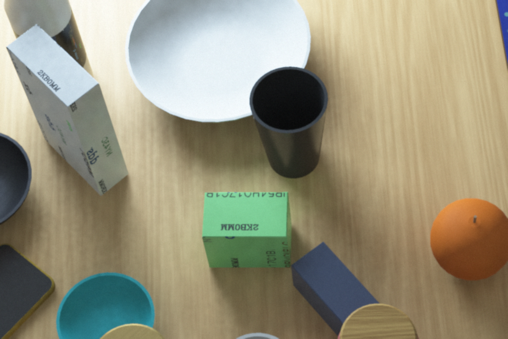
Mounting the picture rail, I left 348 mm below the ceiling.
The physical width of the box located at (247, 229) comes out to 80 mm.
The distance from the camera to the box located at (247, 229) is 1155 mm.
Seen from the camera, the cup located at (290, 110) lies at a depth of 1240 mm.
